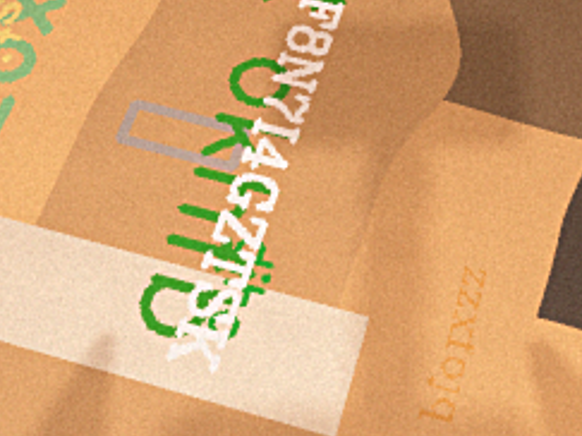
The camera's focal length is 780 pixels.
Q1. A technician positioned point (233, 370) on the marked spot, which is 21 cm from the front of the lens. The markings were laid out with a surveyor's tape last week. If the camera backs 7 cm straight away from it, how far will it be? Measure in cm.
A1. 28

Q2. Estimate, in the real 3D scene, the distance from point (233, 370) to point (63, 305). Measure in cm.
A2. 5.2

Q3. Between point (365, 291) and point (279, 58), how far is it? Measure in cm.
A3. 8.3

